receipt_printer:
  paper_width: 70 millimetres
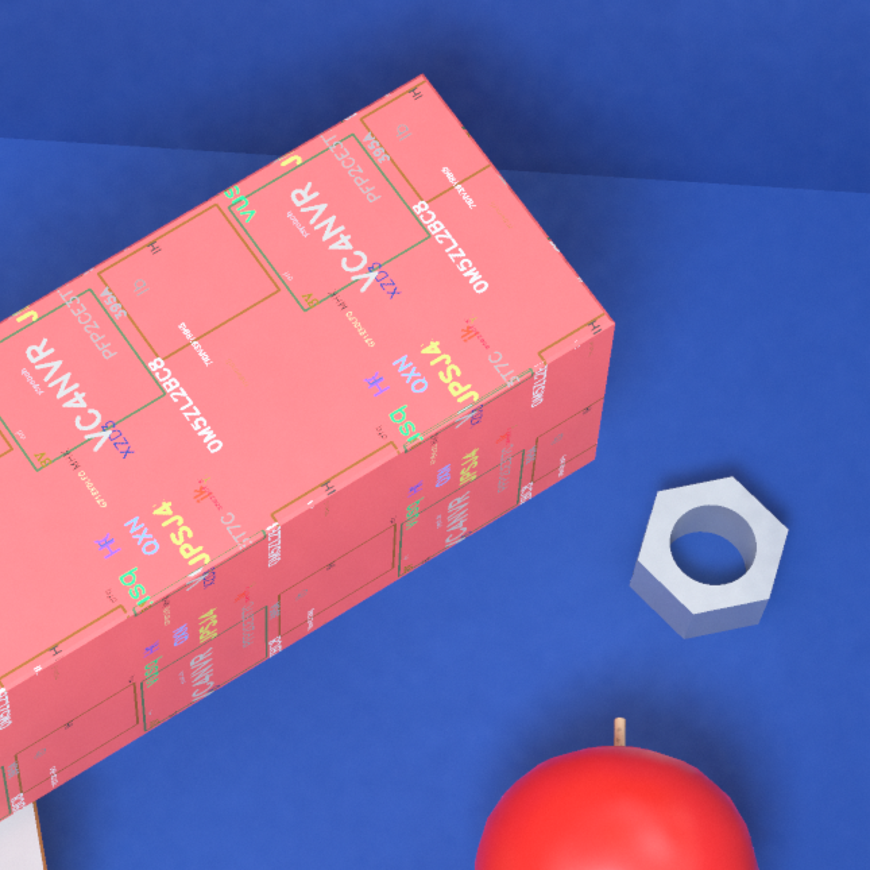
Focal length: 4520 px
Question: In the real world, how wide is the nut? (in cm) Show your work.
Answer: Depth ≈ 107.2 cm
Opposite edges: (644, 539), (773, 577)
Size in pixels = √((773 - 644)² + (577 - 539)²) = 134 px
True size = depth × size in pixels / focal length = 107.2 × 134 / 4520 = 3.2 cm
